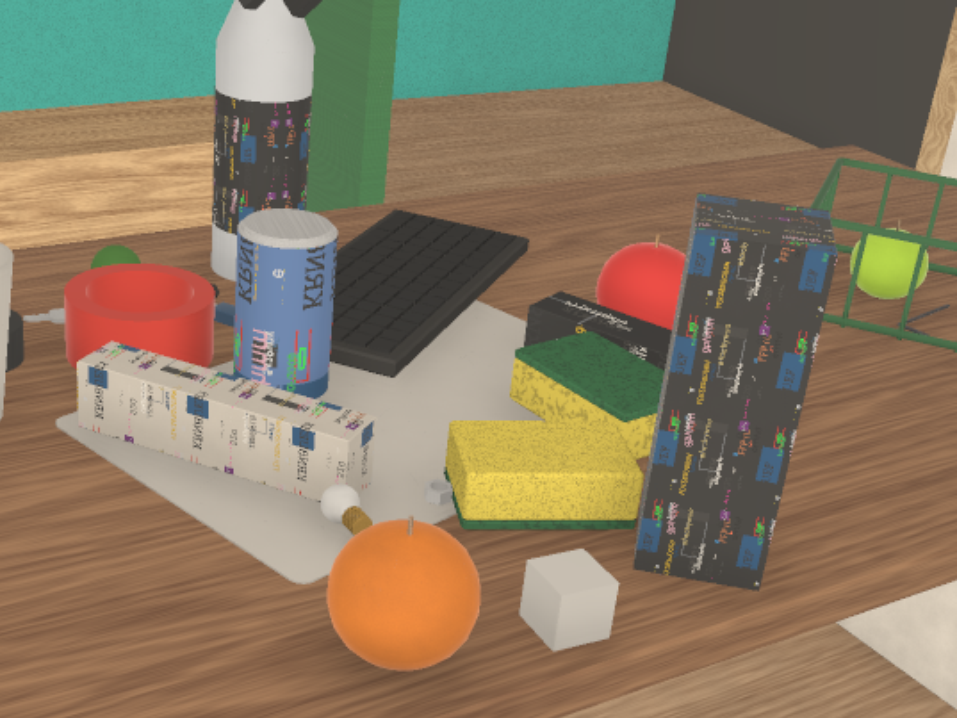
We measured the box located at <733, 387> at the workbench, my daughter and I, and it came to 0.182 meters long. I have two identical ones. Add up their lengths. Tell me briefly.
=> That would be 0.364 meters.
